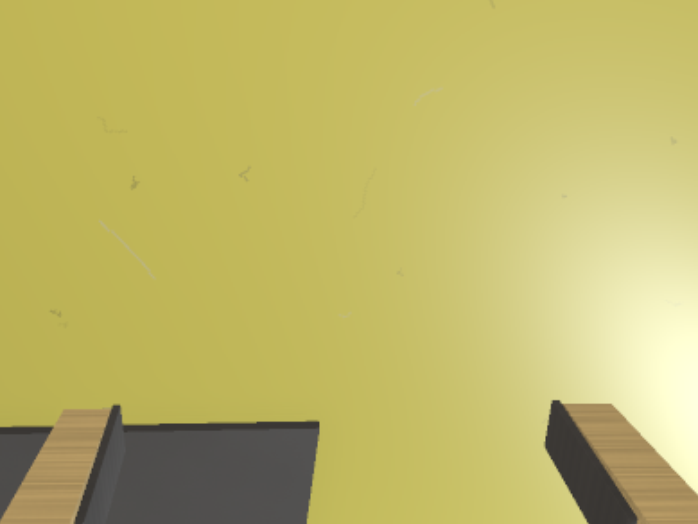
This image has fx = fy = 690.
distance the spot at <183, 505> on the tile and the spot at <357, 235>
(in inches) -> 4.7
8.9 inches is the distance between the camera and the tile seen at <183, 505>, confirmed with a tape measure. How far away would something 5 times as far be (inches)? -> 44.5
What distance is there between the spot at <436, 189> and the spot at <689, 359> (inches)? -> 4.1
